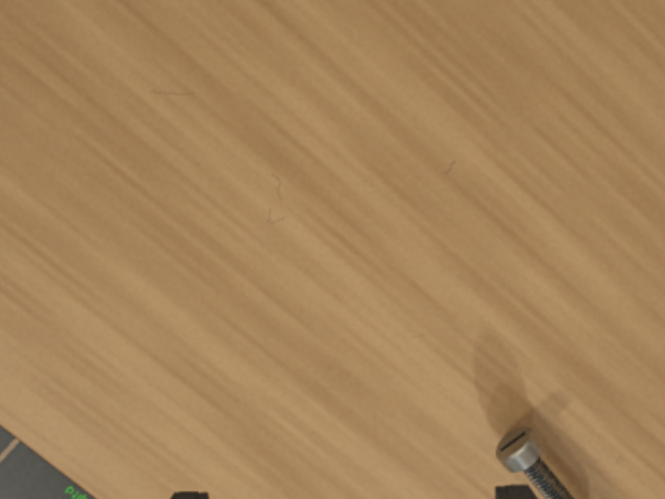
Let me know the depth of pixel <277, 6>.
Around 23.4 cm.
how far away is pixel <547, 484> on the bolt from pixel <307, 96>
I'd say 14.9 cm.
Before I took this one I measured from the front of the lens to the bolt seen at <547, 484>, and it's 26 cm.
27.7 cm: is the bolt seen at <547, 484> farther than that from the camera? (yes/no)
No
